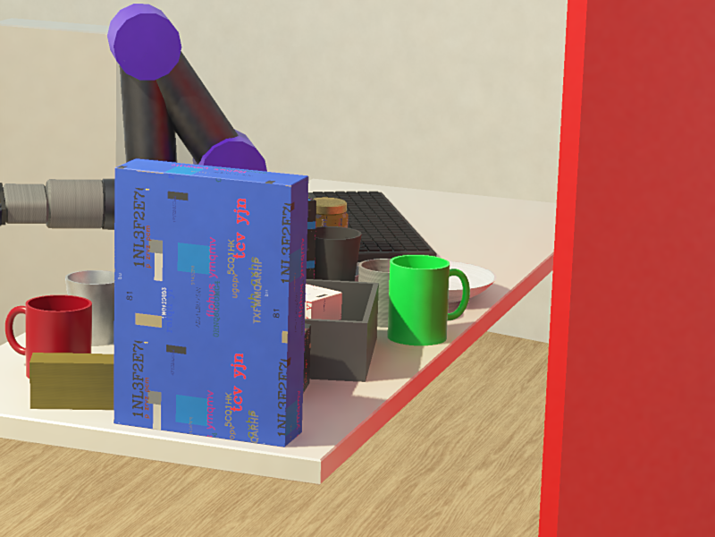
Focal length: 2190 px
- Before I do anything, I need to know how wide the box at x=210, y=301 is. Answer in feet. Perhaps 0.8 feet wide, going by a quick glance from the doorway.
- About 0.7 feet
